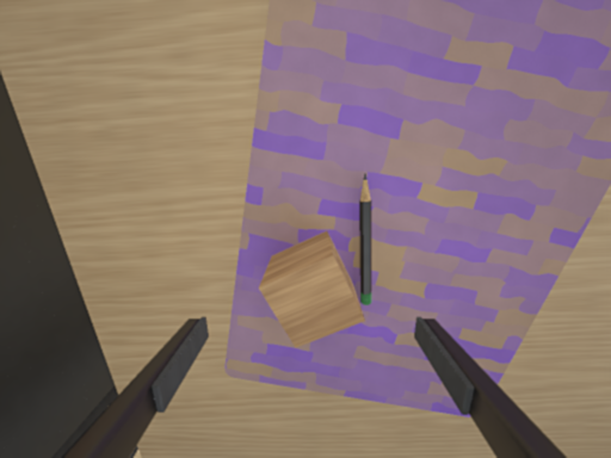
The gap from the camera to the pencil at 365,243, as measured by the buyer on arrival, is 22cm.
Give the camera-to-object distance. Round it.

22cm

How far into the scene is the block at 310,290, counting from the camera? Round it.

18cm

